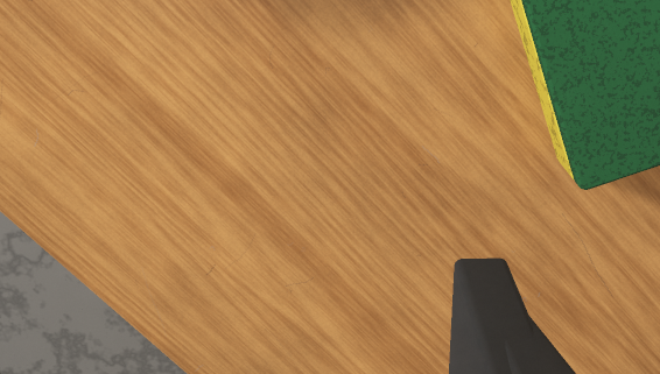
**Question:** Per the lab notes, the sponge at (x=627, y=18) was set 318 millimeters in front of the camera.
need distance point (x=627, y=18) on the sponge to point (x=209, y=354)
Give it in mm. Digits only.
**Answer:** 248

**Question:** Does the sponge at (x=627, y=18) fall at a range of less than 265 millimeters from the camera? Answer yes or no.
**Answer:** No

